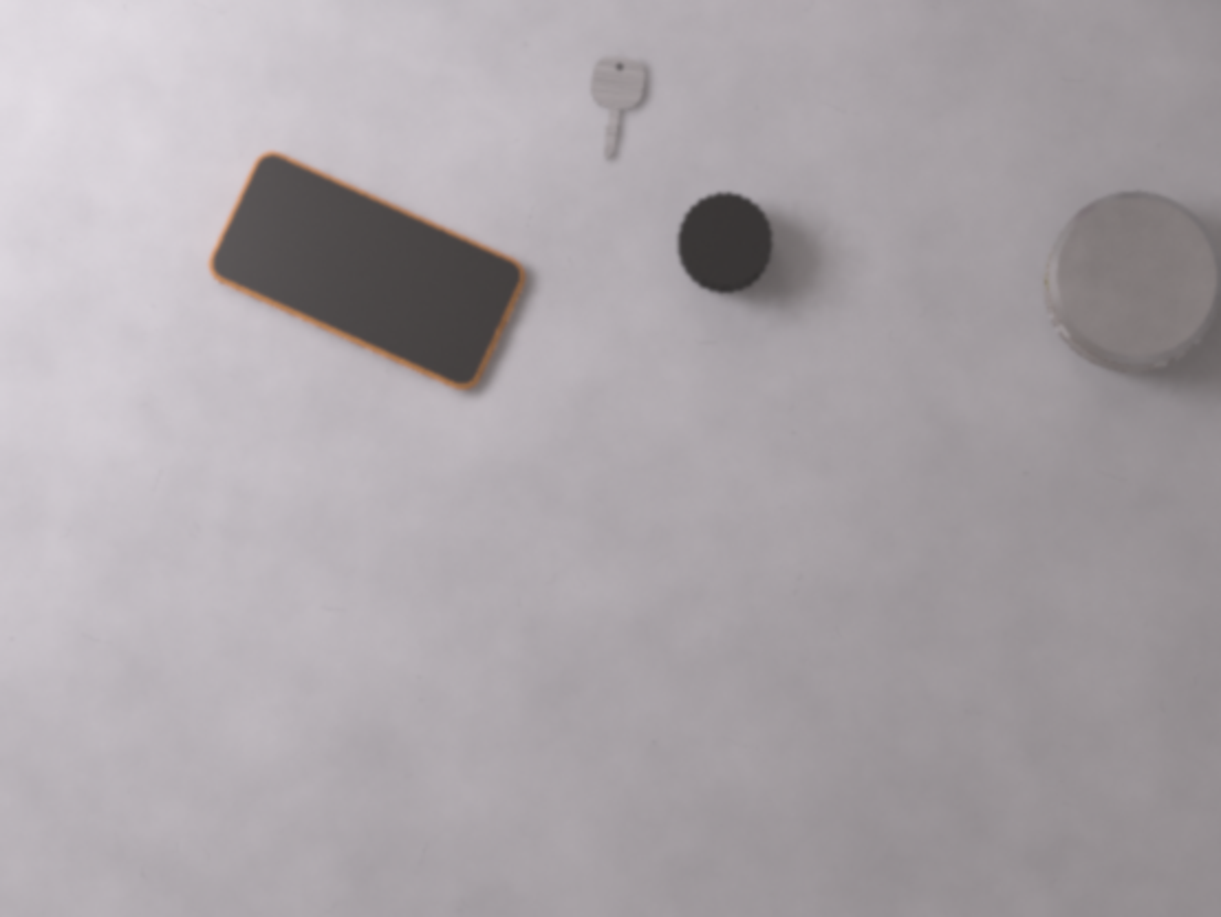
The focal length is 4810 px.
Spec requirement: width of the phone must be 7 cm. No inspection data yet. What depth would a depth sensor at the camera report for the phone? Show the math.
True size ≈ 7.0 cm
Edge pixels: (337, 336), (396, 205)
Size in the image = √((396 − 337)² + (336 − 205)²) = 144 px
Distance = focal length × true size / size in the image = 4810 × 7.0 / 144 = 233.8 cm
